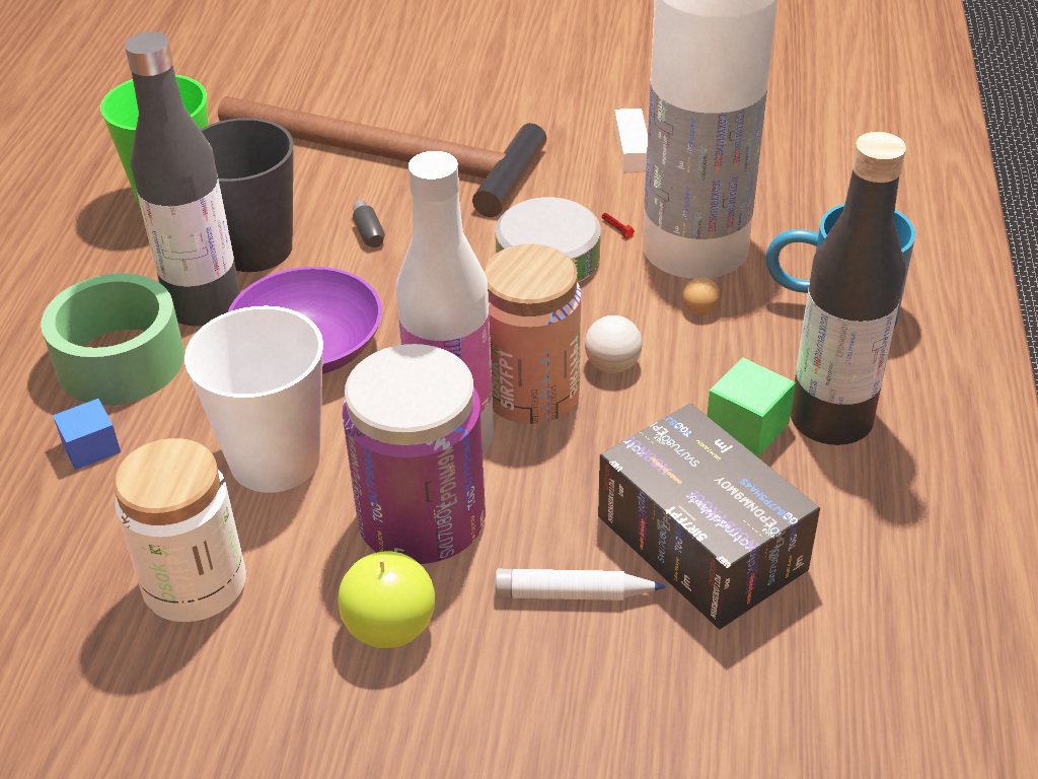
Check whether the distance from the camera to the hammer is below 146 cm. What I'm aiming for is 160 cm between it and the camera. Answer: Yep
